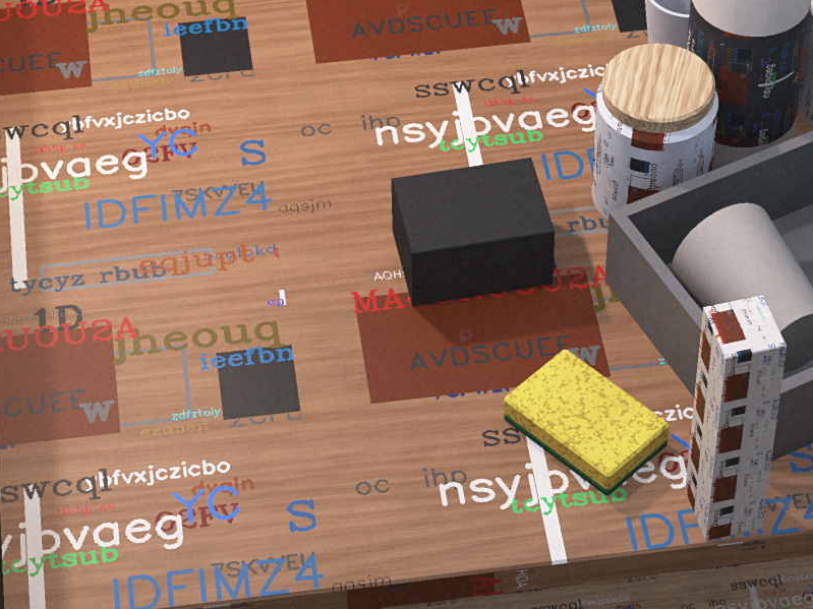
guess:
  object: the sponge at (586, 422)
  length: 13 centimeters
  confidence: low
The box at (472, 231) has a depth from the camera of 201 centimeters.
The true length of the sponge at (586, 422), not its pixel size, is 10 centimeters.
